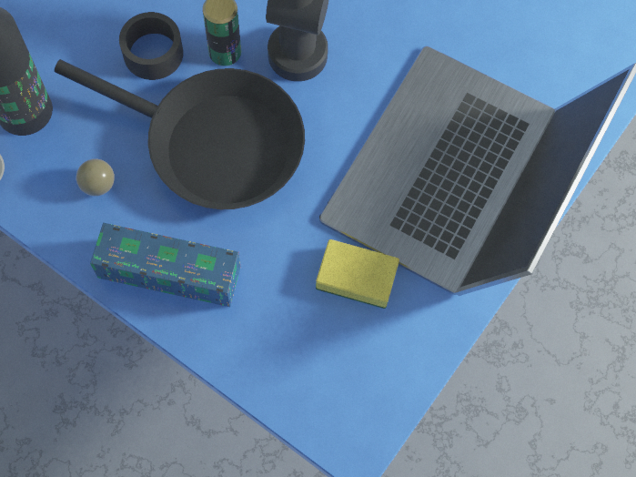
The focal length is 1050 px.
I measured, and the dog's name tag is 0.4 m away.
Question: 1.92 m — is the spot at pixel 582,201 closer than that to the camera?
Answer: no

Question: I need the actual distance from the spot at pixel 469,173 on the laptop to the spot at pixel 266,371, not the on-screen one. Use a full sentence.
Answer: As the crow flies, the spot at pixel 469,173 on the laptop to the spot at pixel 266,371 is 0.44 m.

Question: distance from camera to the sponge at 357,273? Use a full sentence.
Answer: Measured from the camera, the sponge at 357,273 is 1.54 m away.

